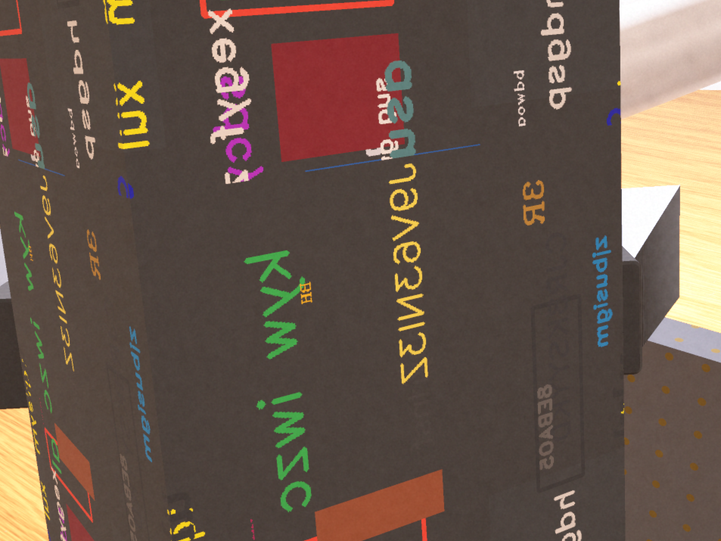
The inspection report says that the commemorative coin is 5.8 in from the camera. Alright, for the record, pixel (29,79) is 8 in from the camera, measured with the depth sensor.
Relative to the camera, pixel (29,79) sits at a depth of 8 in.
